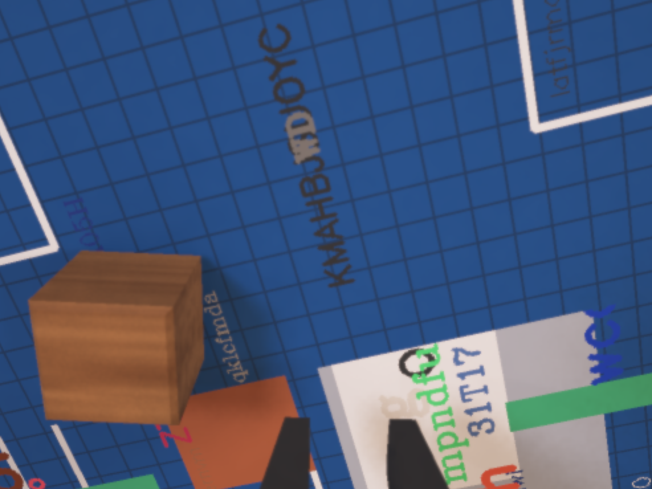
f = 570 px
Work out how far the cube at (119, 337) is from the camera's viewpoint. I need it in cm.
Approximately 11.2 cm.

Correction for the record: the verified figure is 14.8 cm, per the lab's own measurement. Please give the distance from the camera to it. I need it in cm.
14.8 cm.

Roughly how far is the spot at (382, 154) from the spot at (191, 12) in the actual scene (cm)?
Approximately 6.6 cm.

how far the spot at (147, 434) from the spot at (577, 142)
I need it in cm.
Approximately 17.2 cm.

